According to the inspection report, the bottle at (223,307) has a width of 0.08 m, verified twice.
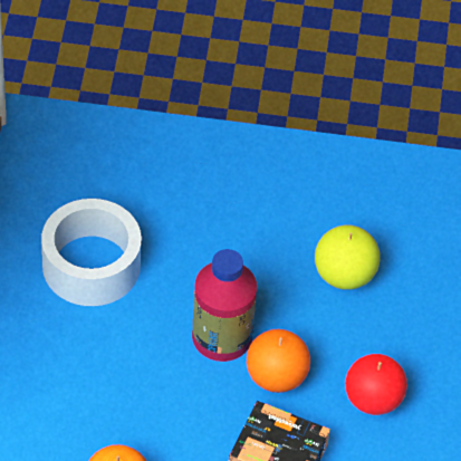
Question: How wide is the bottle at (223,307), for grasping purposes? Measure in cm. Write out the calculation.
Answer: Real size ~ 8.0 cm (your figure)
Answer: 8.0 cm
